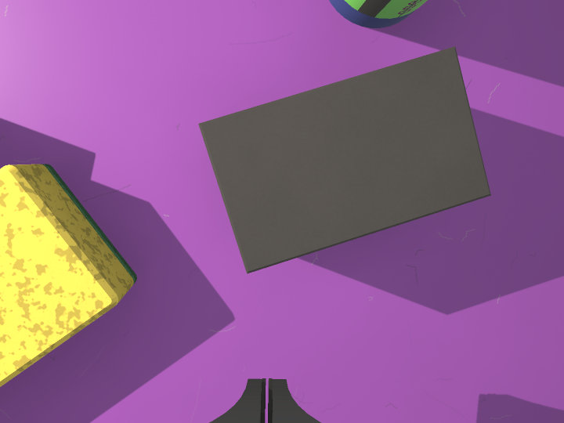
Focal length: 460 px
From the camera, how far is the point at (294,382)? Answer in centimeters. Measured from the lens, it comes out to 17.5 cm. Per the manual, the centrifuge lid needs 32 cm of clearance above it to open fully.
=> 17.5 cm
